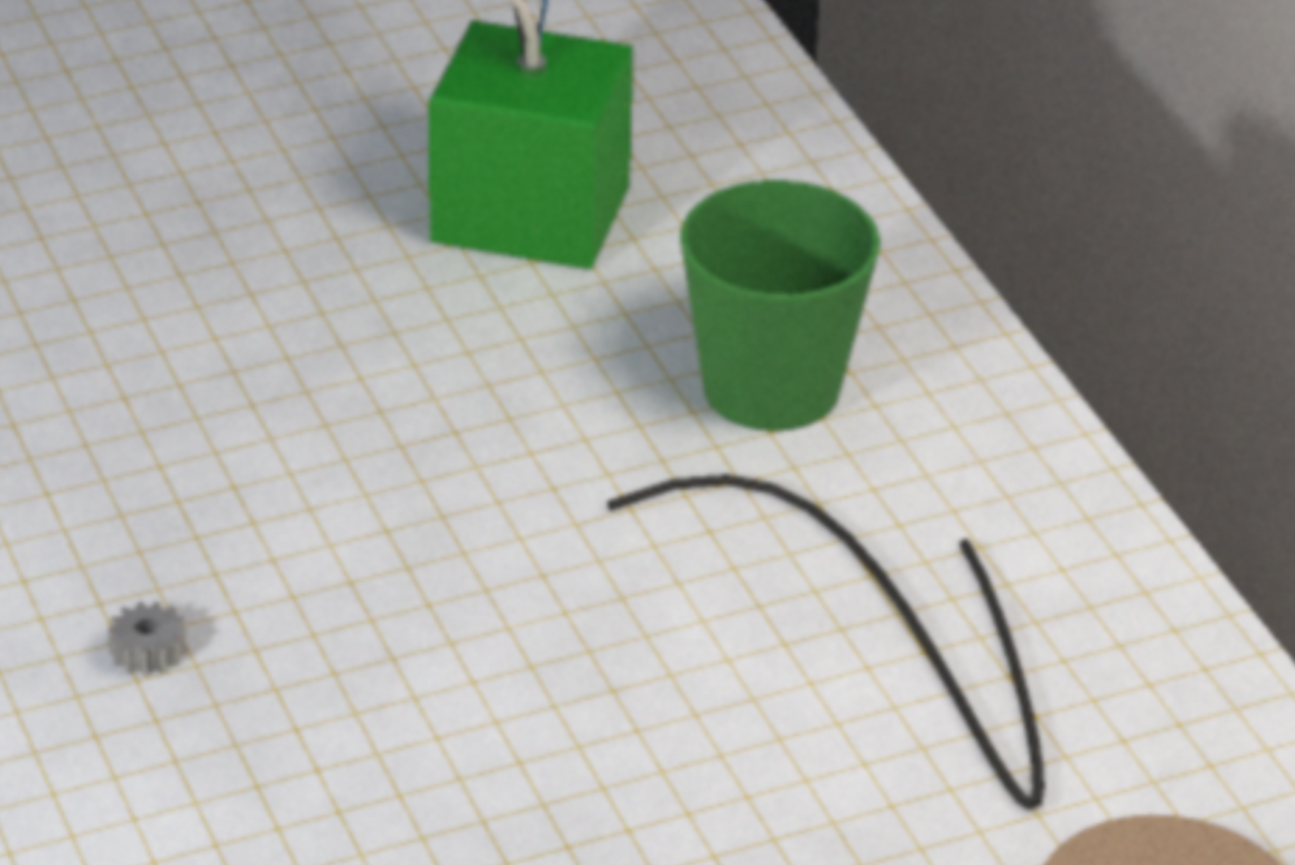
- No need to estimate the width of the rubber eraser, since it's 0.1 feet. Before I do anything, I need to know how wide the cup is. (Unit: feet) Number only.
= 0.2
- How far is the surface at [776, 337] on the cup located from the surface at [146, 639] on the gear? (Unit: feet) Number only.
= 1
